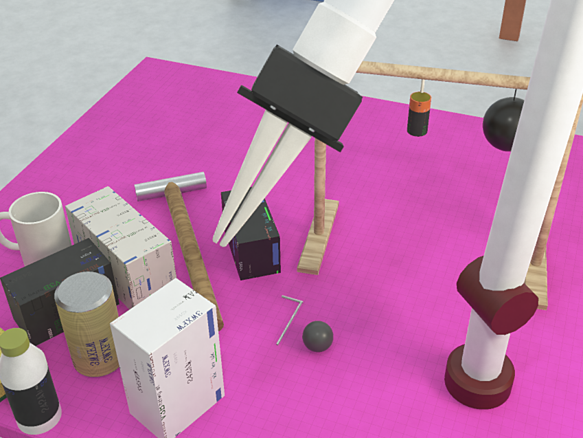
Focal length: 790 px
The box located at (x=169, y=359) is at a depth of 82.2 centimeters.
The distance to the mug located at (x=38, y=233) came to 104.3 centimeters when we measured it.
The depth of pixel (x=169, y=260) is 102.6 centimeters.
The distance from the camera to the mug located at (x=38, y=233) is 104.3 centimeters.
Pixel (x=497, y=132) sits 94.2 centimeters from the camera.
